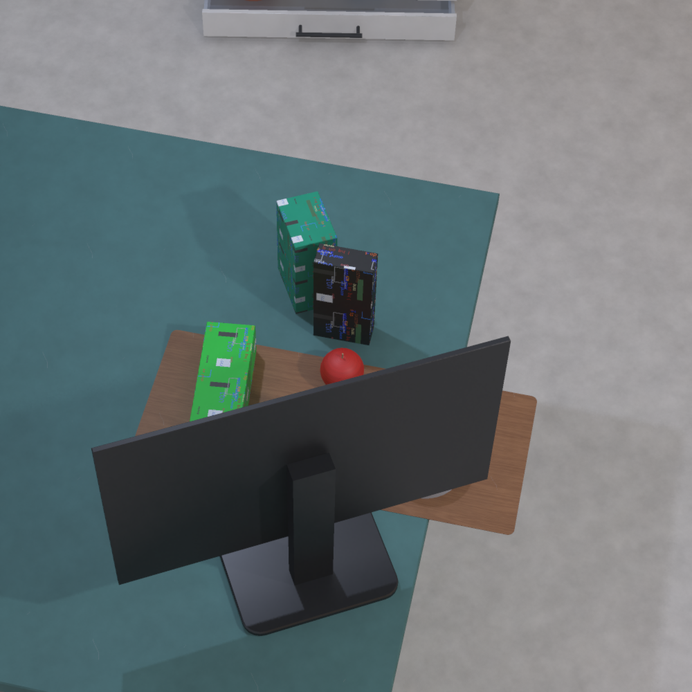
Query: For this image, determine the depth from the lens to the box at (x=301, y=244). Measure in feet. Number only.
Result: 7.7
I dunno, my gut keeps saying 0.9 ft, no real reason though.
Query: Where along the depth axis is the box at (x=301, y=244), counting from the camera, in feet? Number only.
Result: 7.7
